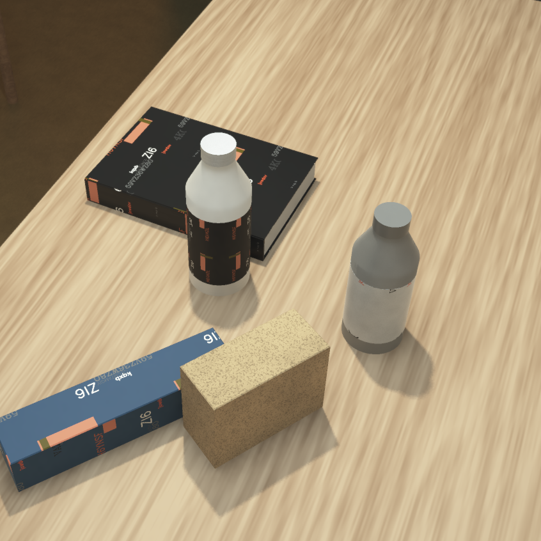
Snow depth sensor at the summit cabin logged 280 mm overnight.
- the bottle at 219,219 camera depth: 778 mm
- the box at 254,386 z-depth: 679 mm
